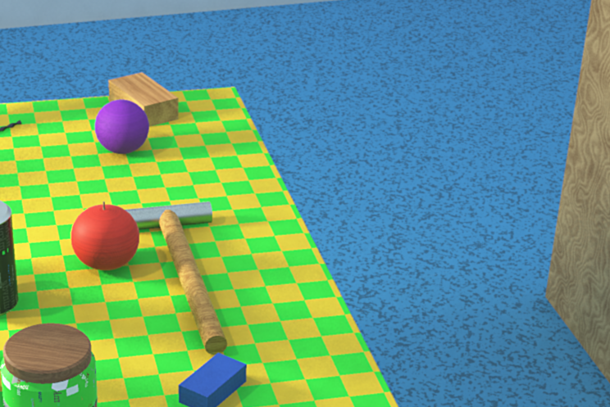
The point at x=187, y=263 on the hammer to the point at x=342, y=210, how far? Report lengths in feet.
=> From the point at x=187, y=263 on the hammer to the point at x=342, y=210 it is 6.2 feet.
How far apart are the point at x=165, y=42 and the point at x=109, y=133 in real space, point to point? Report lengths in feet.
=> Measured in 3D, the distance from the point at x=165, y=42 to the point at x=109, y=133 is 8.5 feet.
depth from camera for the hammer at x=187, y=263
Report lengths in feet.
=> The z-distance from the camera to the hammer at x=187, y=263 is 5.2 feet.
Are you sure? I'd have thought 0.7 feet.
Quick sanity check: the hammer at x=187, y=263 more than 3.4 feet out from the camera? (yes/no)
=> Yes.
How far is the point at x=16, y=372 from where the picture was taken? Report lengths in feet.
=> The scene depth at the point at x=16, y=372 is 4.1 feet.
